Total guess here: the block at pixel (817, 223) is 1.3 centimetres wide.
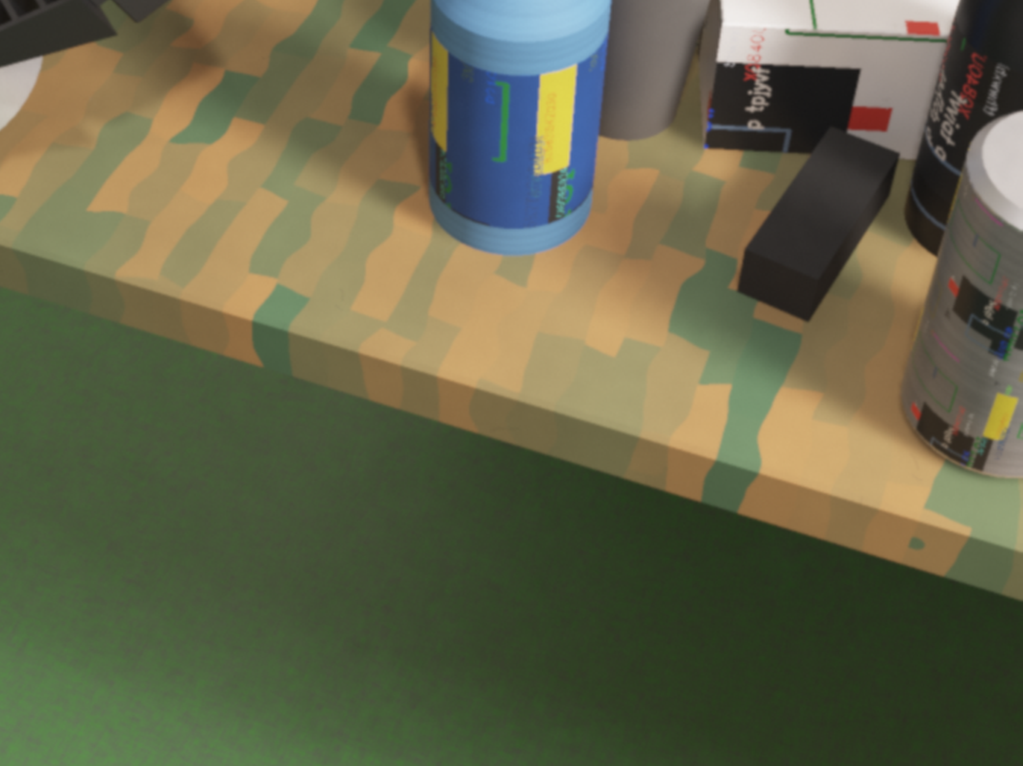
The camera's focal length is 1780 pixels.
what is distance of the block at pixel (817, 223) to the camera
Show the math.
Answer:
True size ~ 3.5 cm
Endpoints: (780, 198), (856, 246)
Apparent size = sqrt((856 - 780)**2 + (246 - 198)**2) = 90 px
Distance = focal length * true size / apparent size = 1780 * 3.5 / 90 = 69.2 cm
